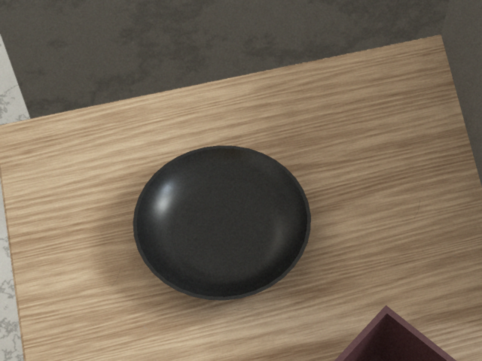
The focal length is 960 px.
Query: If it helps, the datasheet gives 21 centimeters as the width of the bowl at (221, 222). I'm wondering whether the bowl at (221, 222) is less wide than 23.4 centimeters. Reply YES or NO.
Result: YES
